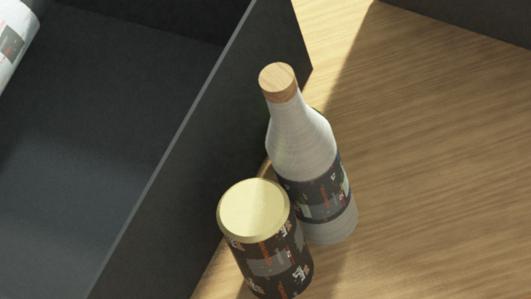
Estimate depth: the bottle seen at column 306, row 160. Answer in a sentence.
Seen from the camera, the bottle seen at column 306, row 160 lies at a depth of 131 cm.
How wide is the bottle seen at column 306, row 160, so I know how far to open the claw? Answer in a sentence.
The physical width of the bottle seen at column 306, row 160 comes out to 6 cm.
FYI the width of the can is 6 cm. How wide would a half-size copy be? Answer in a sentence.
Going by the figure you gave, it's 3 cm.
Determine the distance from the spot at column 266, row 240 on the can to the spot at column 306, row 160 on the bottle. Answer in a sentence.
Measured point to point, the spot at column 266, row 240 on the can and the spot at column 306, row 160 on the bottle are 7 cm apart.
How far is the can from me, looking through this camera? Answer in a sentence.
Relative to the camera, the can sits at a depth of 121 cm.
